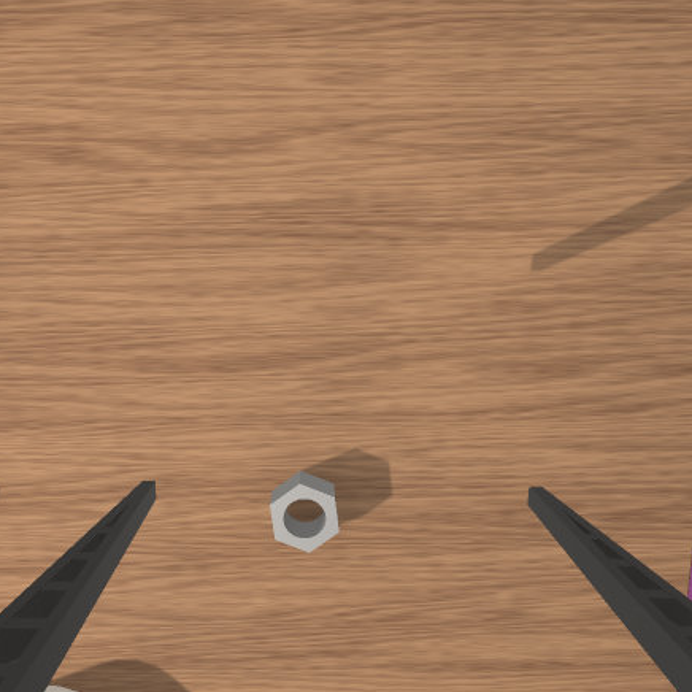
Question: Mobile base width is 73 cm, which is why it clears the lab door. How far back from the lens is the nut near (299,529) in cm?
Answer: 22.1 centimeters

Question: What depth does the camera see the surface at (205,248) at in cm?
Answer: 20.8 centimeters

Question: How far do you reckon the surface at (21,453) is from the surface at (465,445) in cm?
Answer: 18.2 centimeters

